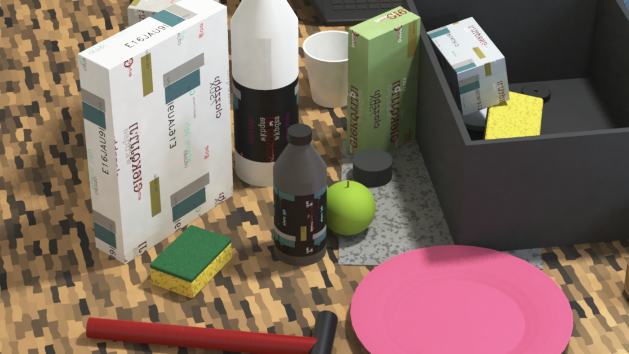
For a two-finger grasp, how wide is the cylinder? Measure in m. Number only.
0.05
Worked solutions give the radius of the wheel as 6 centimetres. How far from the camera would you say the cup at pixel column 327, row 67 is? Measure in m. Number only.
2.32
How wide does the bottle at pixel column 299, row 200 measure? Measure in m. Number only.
0.07
